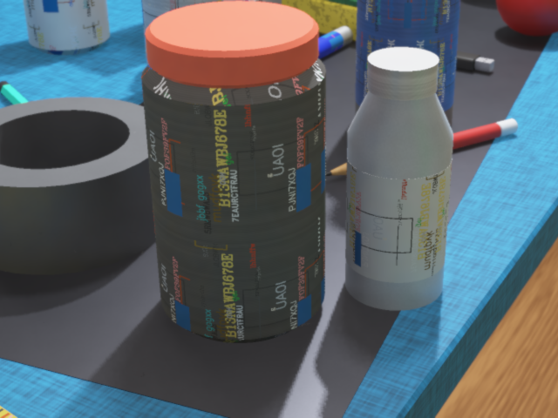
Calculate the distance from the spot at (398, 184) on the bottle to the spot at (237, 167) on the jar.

Approx. 0.076 m.

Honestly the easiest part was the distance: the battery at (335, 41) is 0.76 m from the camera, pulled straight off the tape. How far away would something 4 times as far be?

3.04 m.

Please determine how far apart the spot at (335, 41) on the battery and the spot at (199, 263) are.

Approx. 0.389 m.

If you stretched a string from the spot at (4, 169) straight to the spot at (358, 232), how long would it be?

Approx. 0.175 m.

